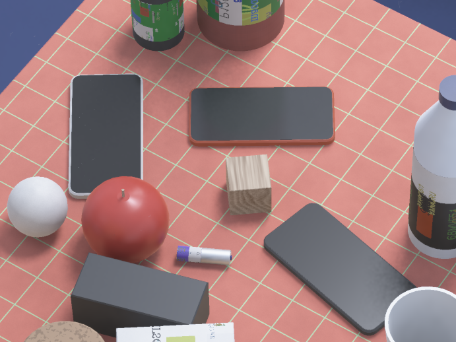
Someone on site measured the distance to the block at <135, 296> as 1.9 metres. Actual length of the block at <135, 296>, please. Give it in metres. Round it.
0.1
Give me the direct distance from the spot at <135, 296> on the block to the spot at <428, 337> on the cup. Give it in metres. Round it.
0.2
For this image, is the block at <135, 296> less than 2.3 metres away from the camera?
yep
